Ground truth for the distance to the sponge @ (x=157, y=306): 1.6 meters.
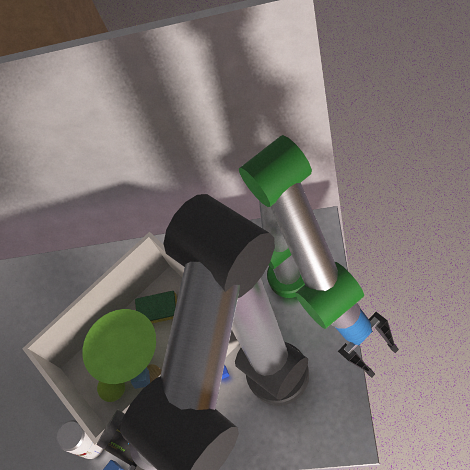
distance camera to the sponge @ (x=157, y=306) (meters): 1.6
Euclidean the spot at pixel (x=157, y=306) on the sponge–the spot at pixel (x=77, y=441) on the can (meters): 0.4
